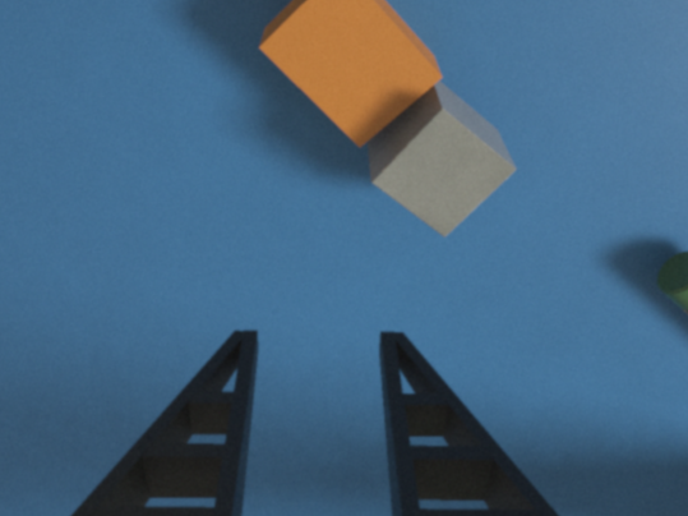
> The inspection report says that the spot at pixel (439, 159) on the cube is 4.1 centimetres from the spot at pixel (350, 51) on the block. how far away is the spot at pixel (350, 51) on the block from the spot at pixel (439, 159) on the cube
4.1 centimetres
